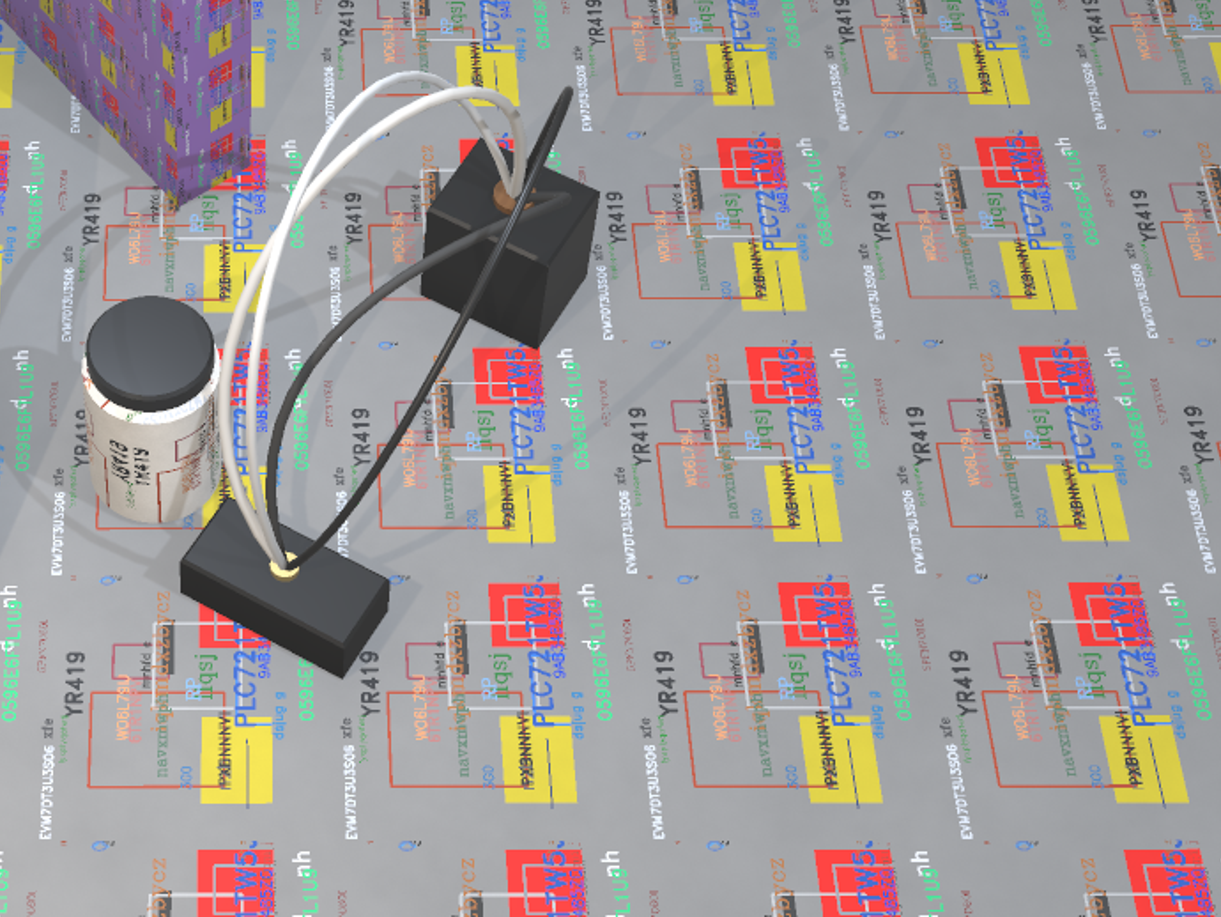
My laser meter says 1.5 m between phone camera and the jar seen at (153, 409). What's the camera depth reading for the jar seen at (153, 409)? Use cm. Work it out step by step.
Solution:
Depth ≈ 150.0 cm (your figure)
So the depth is 150.0 cm.
